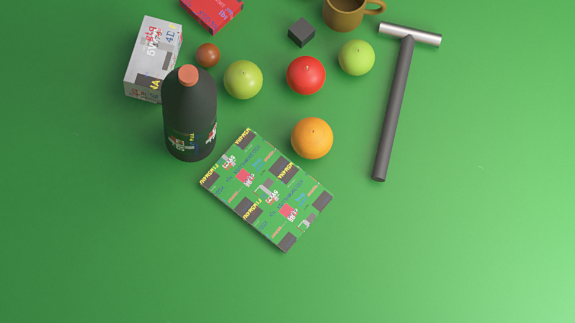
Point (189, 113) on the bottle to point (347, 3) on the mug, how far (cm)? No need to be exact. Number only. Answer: 47
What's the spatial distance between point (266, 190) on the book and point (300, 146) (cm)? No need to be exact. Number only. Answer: 10
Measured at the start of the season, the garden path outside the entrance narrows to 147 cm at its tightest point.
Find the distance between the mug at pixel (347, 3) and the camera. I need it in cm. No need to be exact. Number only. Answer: 262
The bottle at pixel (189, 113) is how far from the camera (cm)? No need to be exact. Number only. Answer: 229
